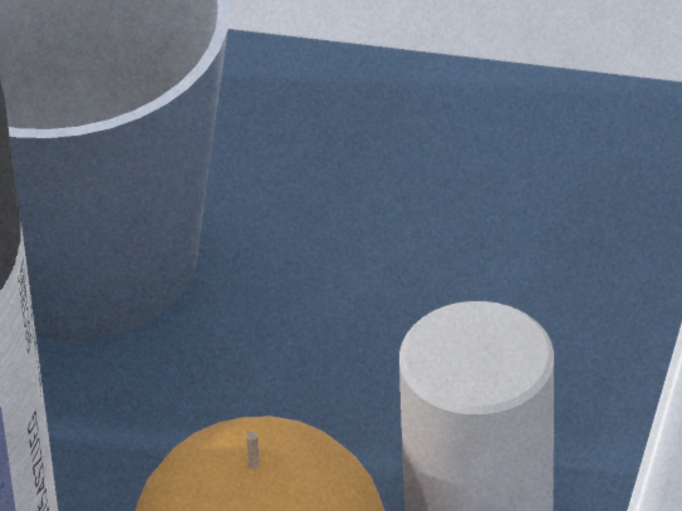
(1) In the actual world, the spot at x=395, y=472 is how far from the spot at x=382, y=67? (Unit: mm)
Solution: 146 mm
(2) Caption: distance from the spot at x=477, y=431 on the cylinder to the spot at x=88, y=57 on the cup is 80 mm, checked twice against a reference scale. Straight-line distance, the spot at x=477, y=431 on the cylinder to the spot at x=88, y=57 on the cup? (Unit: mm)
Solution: 80 mm
